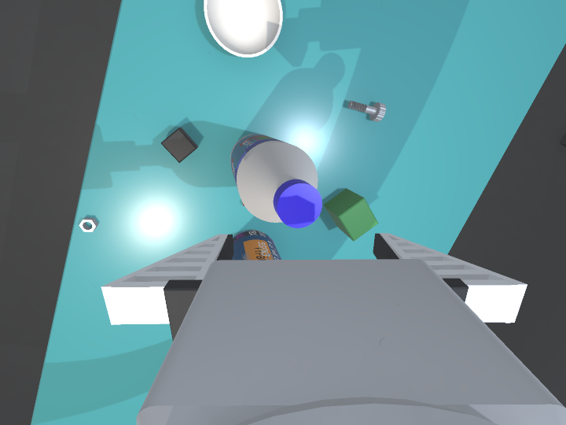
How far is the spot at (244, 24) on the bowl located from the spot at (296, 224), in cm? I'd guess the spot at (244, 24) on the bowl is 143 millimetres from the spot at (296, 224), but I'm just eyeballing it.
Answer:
26.6 centimetres.
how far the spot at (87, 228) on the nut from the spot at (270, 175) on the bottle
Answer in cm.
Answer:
28 centimetres.
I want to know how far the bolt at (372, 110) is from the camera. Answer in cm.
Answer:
36.8 centimetres.
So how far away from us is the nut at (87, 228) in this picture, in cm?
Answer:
34.7 centimetres.
